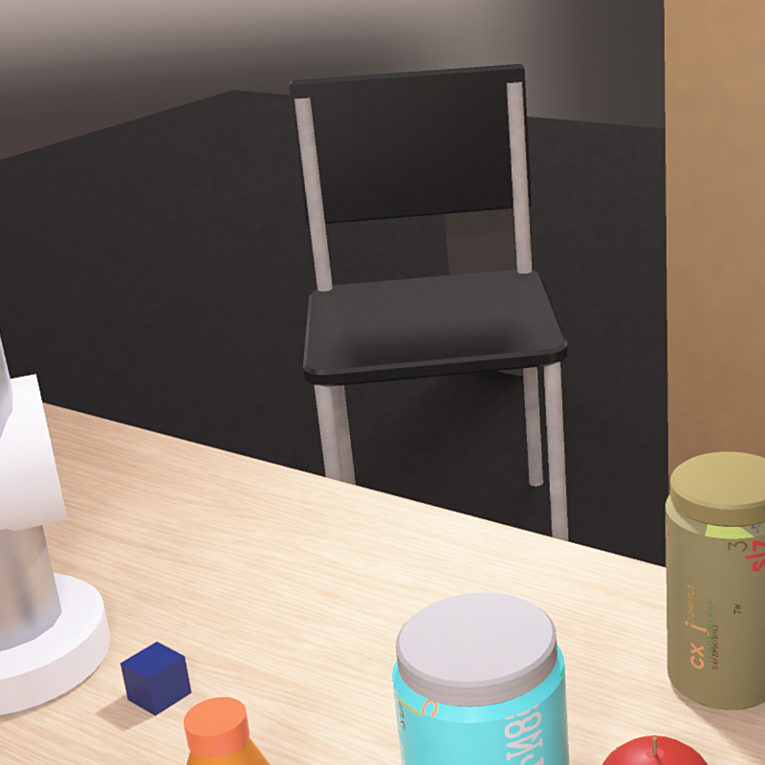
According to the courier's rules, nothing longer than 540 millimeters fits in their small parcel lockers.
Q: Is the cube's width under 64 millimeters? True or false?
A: True.
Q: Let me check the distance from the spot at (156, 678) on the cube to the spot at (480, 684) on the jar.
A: 320 millimeters.
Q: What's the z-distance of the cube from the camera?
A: 869 millimeters.
